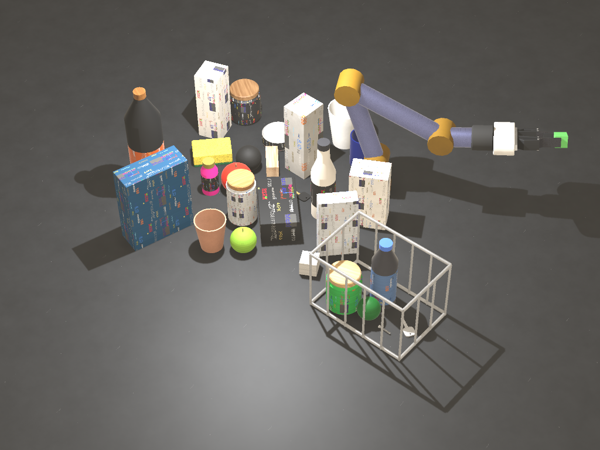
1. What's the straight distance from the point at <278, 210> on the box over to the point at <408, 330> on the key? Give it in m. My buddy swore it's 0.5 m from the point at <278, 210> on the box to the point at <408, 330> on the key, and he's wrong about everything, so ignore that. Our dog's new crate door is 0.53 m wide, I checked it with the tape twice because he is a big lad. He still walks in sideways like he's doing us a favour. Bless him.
Approx. 0.45 m
